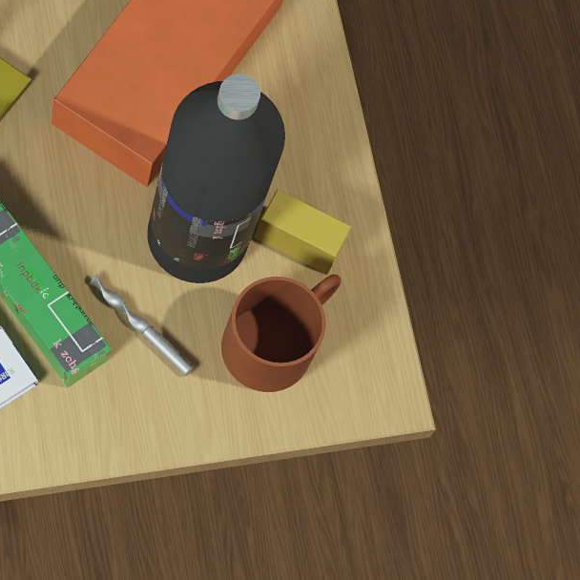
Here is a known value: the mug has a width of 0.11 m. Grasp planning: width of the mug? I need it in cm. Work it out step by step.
True size = 11.0 cm (given)
Answer: 11.0 cm
